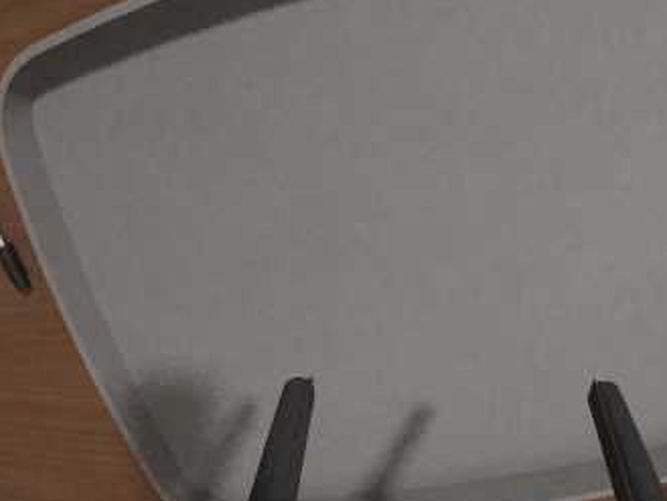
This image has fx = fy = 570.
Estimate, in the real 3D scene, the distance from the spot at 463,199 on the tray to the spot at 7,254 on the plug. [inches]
7
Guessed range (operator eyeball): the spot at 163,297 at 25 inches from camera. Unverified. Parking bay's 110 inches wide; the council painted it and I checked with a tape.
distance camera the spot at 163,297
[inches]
8
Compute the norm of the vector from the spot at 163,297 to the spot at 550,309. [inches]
6
